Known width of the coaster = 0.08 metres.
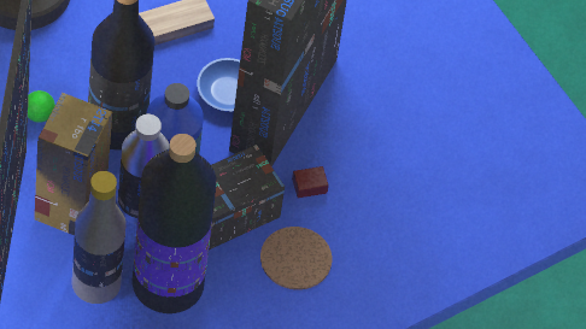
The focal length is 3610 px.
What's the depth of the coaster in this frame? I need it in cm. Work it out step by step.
Real size = 8.0 cm (given)
Opposite edges: (261, 258), (330, 258)
Apparent size = 330 - 261 = 69 px
Depth = focal length * real size / apparent size = 3610 * 8.0 / 69 = 418.6 cm
